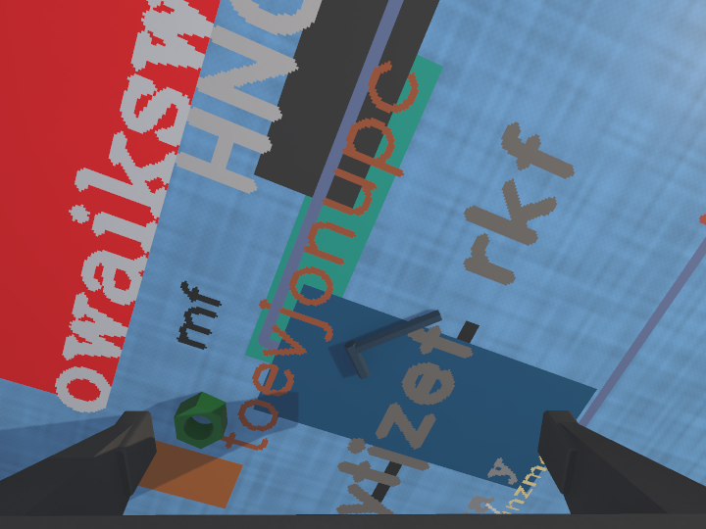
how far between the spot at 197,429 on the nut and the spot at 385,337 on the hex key 77 millimeters
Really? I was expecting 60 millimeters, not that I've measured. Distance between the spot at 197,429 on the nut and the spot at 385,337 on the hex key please 77 millimeters
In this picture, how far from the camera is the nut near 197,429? 168 millimeters
